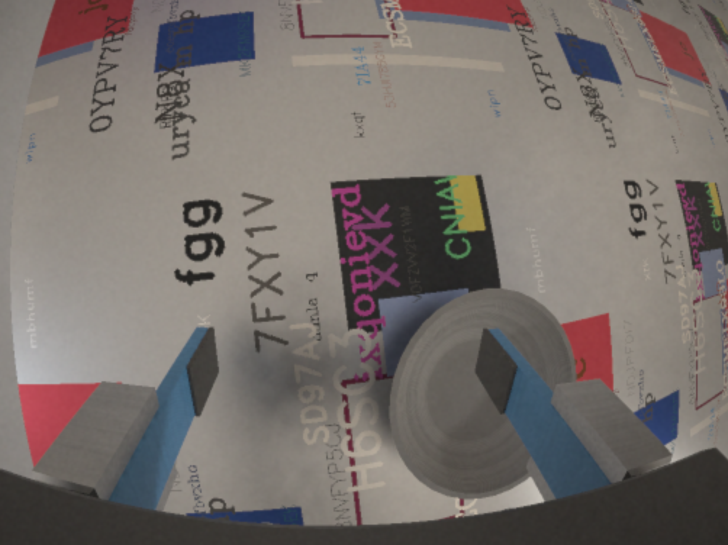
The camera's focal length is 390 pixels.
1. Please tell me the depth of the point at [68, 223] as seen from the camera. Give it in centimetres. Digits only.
15.9
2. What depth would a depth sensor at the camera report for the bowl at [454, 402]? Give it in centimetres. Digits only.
18.1
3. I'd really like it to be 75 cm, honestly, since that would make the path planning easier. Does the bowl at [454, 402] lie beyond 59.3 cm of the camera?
No
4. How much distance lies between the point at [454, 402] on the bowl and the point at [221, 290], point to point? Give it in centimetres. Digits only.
12.2
